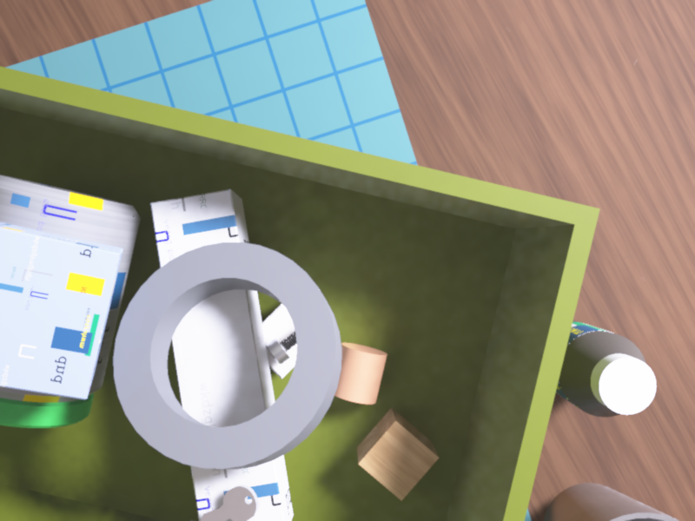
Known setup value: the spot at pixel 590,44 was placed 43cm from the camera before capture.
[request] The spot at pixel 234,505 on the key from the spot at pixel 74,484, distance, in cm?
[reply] 13.4cm
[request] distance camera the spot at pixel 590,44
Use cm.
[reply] 43cm
